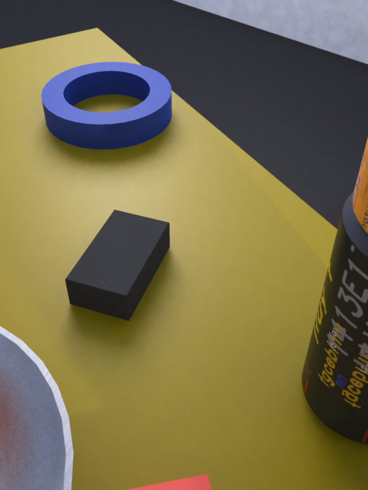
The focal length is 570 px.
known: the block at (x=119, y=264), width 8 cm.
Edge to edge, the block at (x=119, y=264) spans 8 cm.
